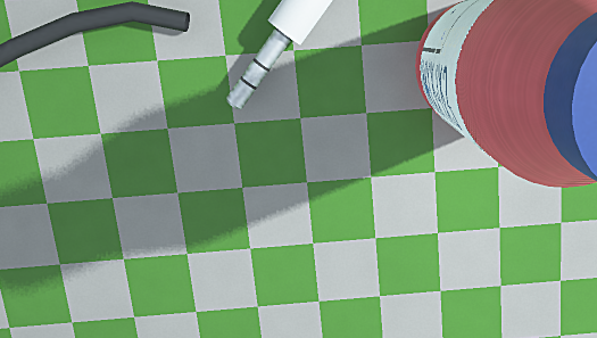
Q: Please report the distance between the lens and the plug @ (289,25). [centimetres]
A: 20.2
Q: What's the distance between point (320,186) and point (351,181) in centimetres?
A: 1.2
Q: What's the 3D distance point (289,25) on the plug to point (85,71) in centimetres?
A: 7.3
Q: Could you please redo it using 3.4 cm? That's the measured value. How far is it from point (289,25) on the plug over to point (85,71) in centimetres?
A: 3.4
